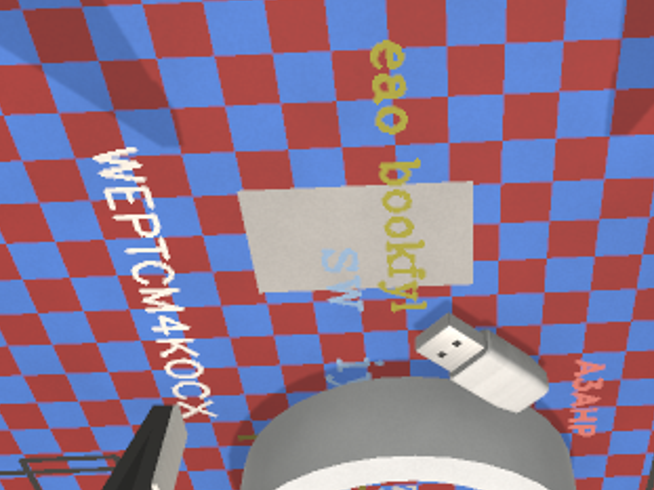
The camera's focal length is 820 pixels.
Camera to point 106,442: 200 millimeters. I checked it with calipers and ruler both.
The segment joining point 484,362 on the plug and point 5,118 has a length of 98 millimeters.
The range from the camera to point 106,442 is 200 millimeters.
